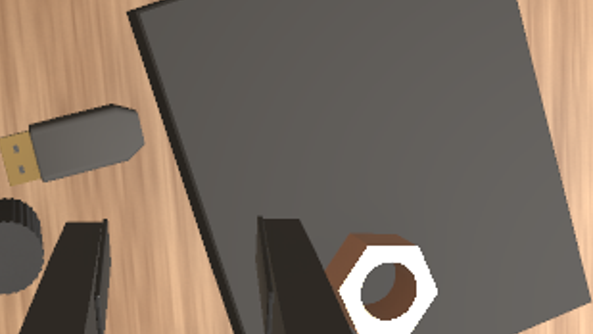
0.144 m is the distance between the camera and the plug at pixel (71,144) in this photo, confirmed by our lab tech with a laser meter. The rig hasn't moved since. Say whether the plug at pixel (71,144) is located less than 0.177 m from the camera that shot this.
Yep

